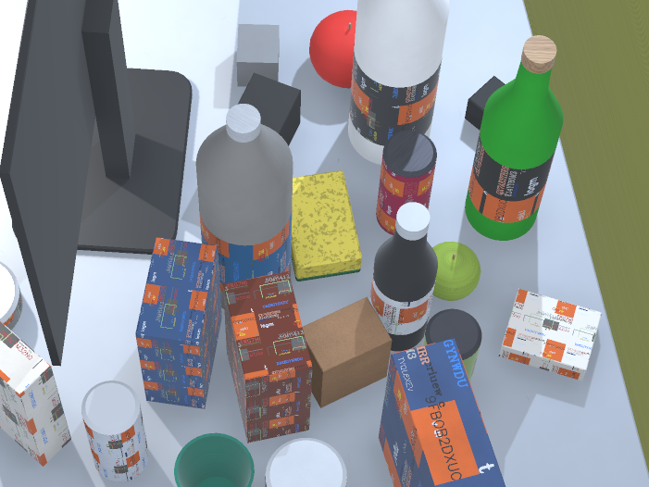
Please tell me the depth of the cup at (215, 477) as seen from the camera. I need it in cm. 171 cm
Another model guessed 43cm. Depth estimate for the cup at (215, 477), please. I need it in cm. 171 cm
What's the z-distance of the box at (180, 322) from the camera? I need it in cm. 161 cm
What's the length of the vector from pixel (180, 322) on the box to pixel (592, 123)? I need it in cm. 105 cm
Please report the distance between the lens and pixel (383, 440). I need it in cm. 170 cm
